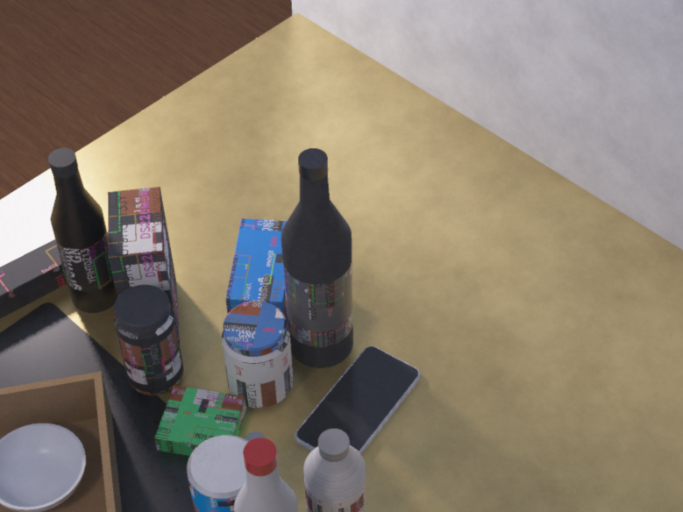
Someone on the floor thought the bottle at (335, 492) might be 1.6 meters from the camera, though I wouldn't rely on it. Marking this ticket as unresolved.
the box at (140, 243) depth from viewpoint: 1.4 meters
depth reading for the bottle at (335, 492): 1.3 meters
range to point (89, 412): 1.4 meters
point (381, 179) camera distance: 1.7 meters
